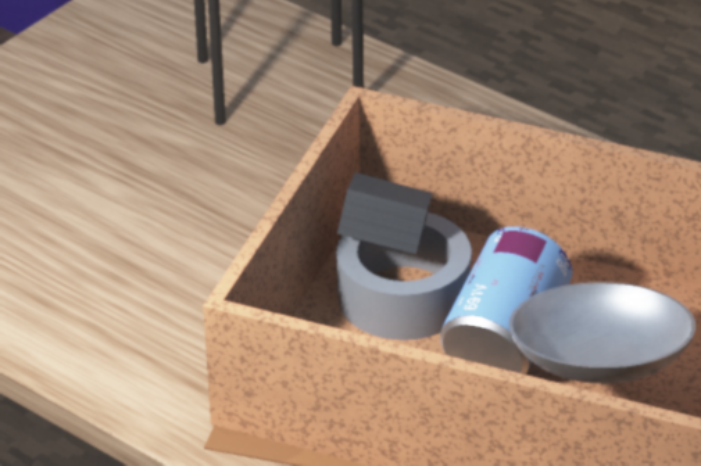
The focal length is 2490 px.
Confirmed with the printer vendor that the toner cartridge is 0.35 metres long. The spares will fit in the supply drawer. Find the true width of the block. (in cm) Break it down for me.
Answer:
Distance from the camera ~ 199.0 cm
Edge pixels: (344, 202), (423, 223)
Size in pixels = sqrt((423 - 344)**2 + (223 - 202)**2) = 82 px
True size = distance from the camera * size in pixels / focal length = 199.0 * 82 / 2490 = 6.6 cm
